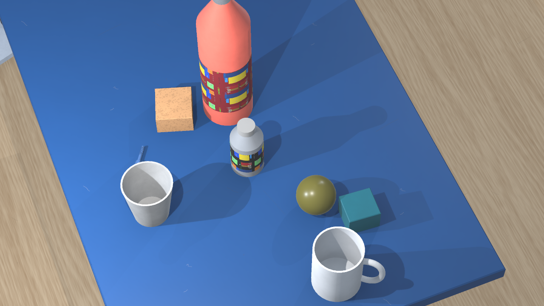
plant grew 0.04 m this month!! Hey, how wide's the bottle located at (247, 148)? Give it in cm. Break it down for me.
Distance from the camera ~ 212.2 cm
Endpoints: (230, 148), (263, 146)
Span in the image = sqrt((263 - 230)**2 + (148 - 146)**2) = 33 px
Focal length ~ 1280 px
Actual span = distance from the camera * span in the image / focal length = 212.2 * 33 / 1280 = 5.5 cm
